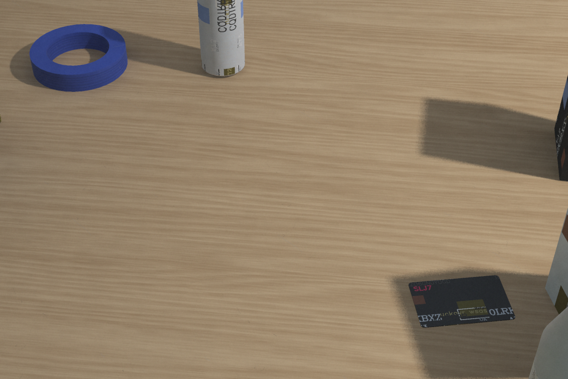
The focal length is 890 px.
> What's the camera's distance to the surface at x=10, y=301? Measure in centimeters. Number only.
81
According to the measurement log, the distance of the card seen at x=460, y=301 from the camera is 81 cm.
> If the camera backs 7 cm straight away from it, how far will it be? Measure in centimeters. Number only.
88
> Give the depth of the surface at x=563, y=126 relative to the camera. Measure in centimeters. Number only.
95
